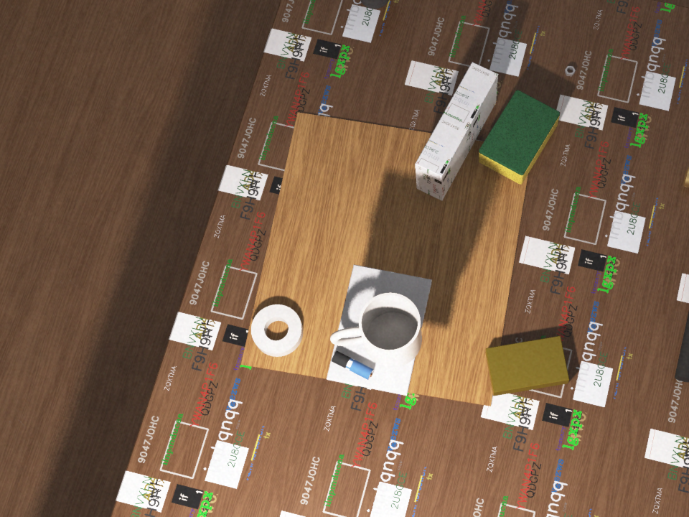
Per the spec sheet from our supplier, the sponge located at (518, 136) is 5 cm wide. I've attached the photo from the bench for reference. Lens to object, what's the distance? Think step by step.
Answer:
Real size = 5.0 cm (from the question)
Endpoints: (496, 123), (541, 150)
Apparent size = sqrt((541 - 496)^2 + (150 - 123)^2) = 52 px
Focal length: about 1240 px
Depth = focal length * real size / apparent size = 1240 * 5.0 / 52 = 119.2 cm
